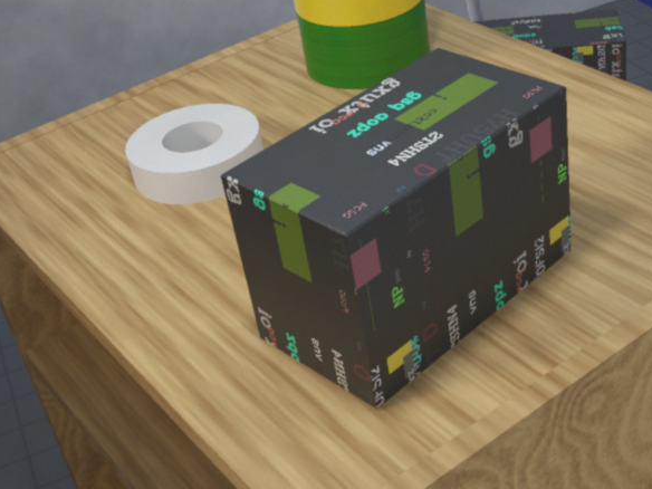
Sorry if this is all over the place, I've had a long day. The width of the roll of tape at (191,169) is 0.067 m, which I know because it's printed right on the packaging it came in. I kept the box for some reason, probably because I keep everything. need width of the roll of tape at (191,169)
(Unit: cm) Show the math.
True size = 6.7 cm (as stated)
There's nothing to calculate: the width is 6.7 cm.
